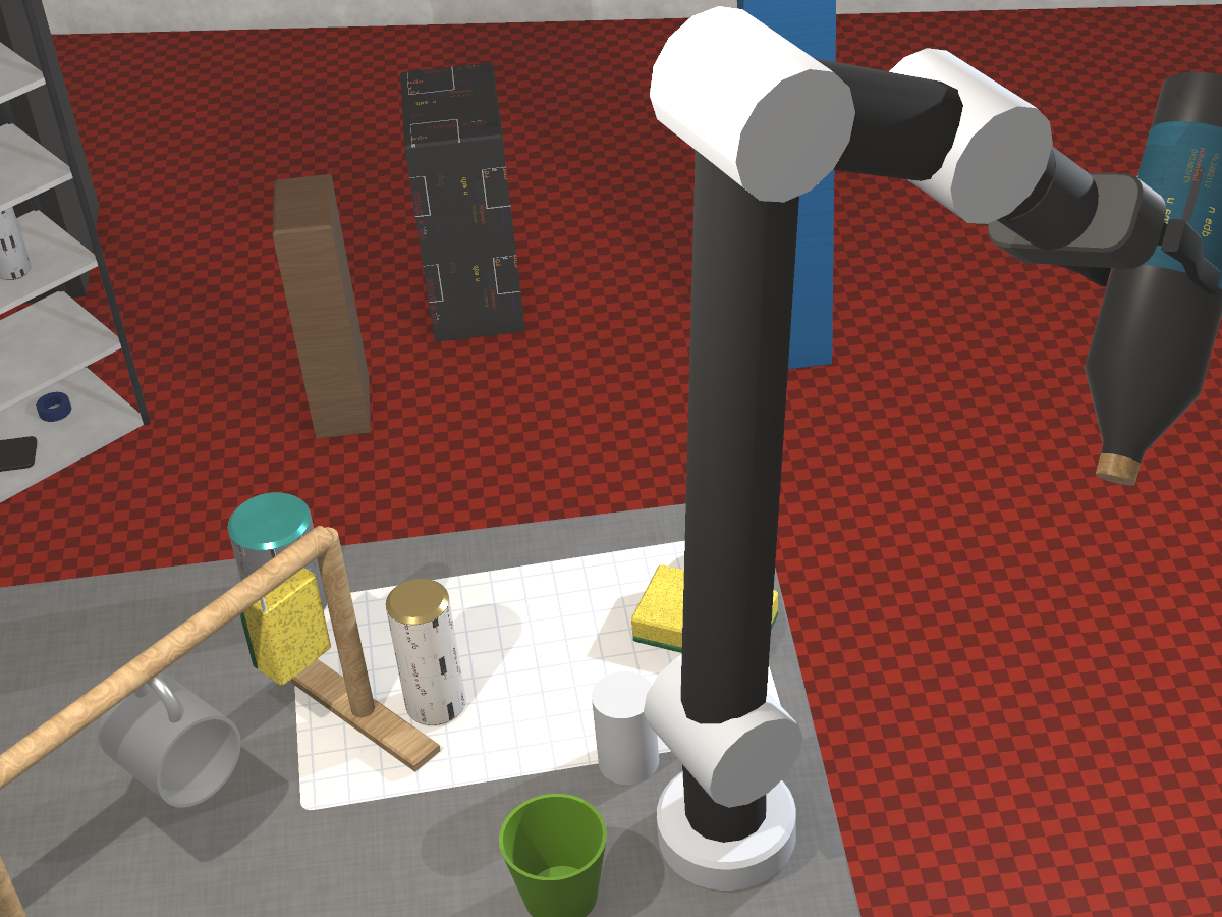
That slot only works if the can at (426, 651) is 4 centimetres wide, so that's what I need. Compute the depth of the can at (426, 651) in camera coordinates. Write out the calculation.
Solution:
Physical span ≈ 5.1 cm
Edge pixels: (396, 657), (456, 645)
Span in pixels = √((456 - 396)² + (657 - 645)²) = 61 px
Focal length ≈ 2010 px
Distance from the camera = focal length · physical span / span in pixels = 2010 · 5.1 / 61 = 168.0 cm
